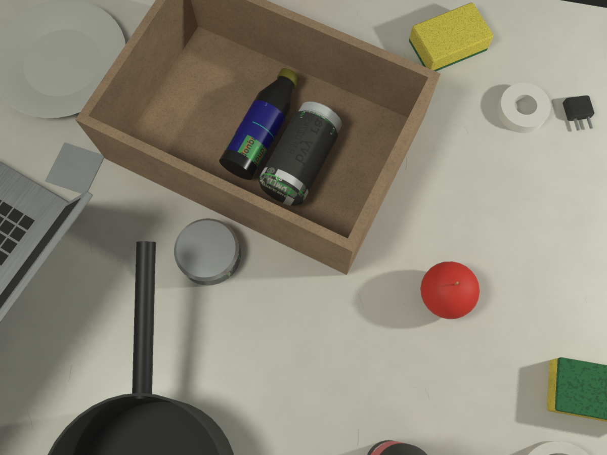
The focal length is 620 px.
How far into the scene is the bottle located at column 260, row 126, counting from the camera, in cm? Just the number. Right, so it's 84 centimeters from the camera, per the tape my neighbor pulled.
84

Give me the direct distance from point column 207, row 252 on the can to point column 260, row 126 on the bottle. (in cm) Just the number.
18.3

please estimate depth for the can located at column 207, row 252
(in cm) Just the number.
80.8

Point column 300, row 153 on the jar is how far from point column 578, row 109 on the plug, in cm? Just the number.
40.7

